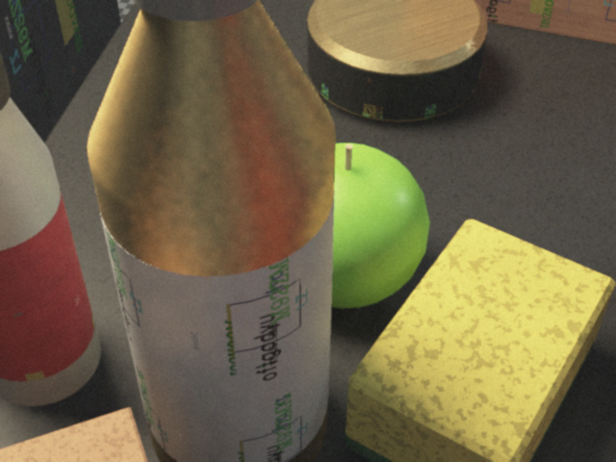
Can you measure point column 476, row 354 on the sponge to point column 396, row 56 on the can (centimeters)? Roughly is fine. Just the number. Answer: 17
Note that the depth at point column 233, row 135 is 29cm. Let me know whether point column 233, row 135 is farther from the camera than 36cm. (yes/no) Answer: no
